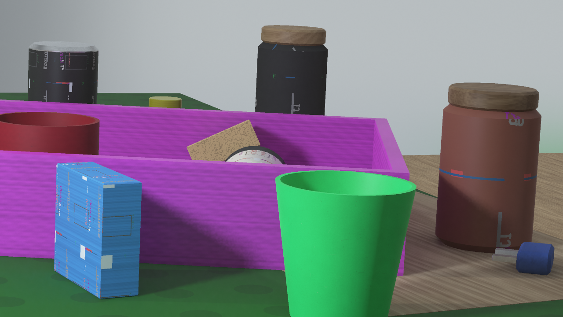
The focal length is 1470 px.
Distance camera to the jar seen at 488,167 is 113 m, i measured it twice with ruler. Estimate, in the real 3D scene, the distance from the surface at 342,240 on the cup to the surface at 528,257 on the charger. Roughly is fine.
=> 24 cm
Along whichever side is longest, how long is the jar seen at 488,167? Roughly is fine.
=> 13 cm
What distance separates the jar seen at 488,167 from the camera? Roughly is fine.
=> It looks closer to 113 cm, so I'd double-check that 113 m.
